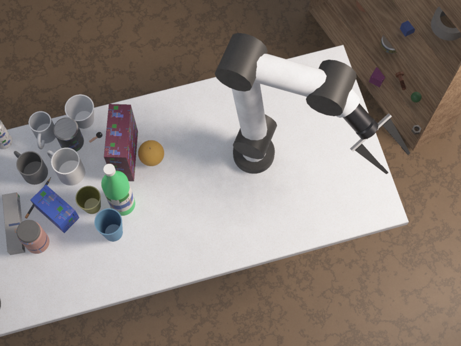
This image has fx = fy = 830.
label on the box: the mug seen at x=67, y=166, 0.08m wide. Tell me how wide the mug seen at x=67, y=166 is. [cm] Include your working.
True size = 8.0 cm (your figure)
No estimate is needed, so the answer is 8.0 cm.
